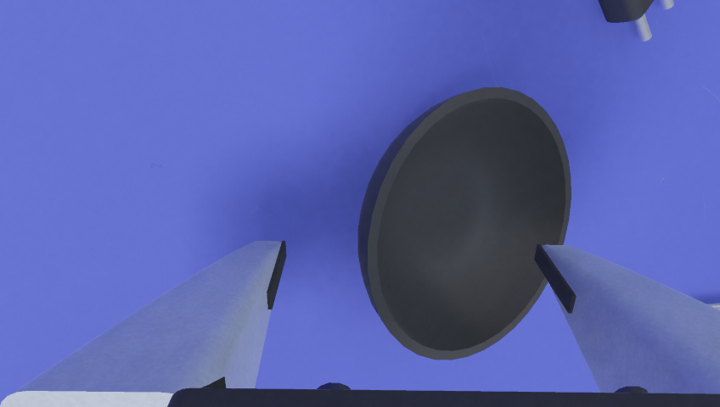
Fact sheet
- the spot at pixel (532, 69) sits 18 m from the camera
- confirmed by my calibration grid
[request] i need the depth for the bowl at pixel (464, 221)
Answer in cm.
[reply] ~17.2 centimeters.
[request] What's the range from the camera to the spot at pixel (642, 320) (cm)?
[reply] ~8.5 centimeters.
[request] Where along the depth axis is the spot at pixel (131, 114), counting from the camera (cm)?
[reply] ~11.2 centimeters.
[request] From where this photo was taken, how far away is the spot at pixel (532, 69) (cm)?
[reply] I think there's been a mix-up: it looks like 18.1 centimeters, not 18 m.
